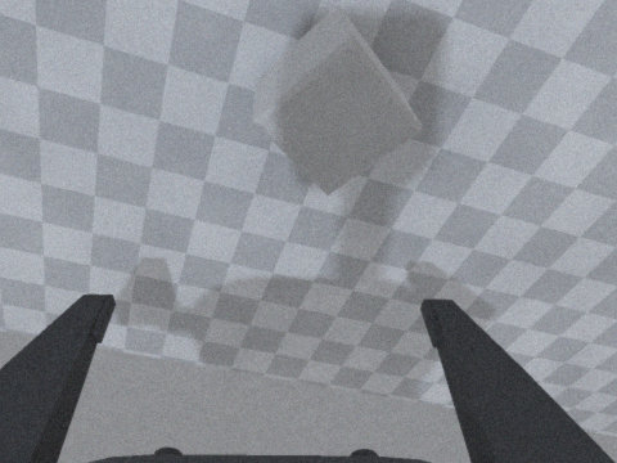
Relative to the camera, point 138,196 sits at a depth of 154 mm.
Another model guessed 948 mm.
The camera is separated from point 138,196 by 154 mm.
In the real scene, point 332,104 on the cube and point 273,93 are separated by 16 mm, point to point.
